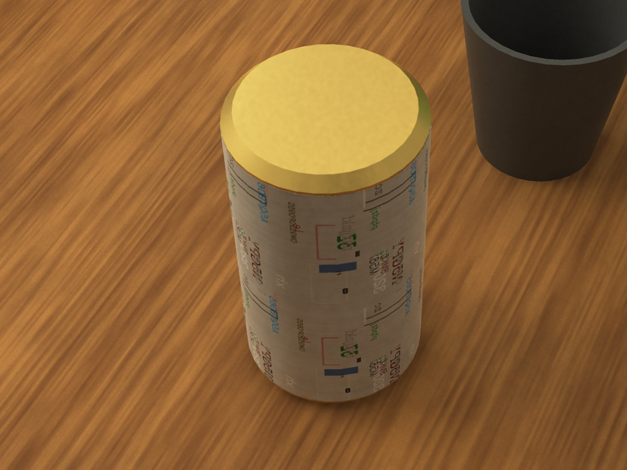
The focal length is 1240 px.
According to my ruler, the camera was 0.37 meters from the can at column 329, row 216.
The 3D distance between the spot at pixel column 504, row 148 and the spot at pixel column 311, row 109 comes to 0.152 meters.
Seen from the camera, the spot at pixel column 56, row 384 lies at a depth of 0.462 meters.
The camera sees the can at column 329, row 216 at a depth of 0.37 meters.
